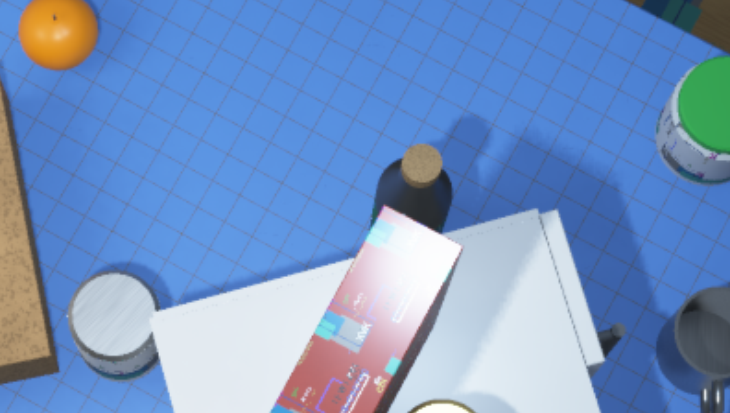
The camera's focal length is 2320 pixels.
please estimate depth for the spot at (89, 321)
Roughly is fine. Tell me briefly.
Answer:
6 feet, roughly.
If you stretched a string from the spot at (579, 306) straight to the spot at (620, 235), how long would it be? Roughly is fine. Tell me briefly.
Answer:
~1 foot
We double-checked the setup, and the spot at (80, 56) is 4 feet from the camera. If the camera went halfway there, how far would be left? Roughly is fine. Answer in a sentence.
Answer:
That would be 2 feet.
